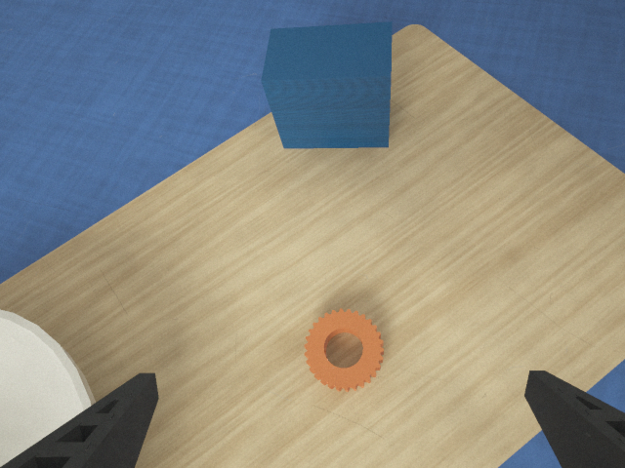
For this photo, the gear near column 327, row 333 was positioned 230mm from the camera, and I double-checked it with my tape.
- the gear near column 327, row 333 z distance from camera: 230mm
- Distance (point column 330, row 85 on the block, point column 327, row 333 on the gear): 142mm
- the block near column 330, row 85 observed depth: 242mm
